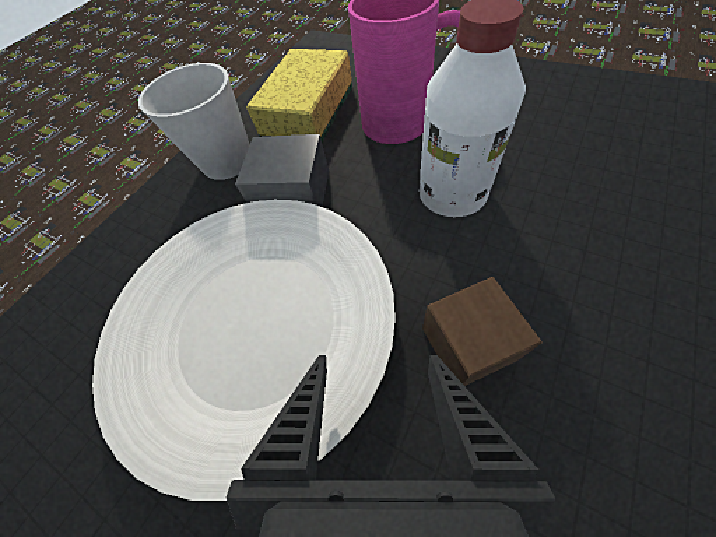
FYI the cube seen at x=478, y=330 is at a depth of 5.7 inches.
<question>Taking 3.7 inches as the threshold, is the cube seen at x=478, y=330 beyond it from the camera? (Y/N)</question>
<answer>Y</answer>
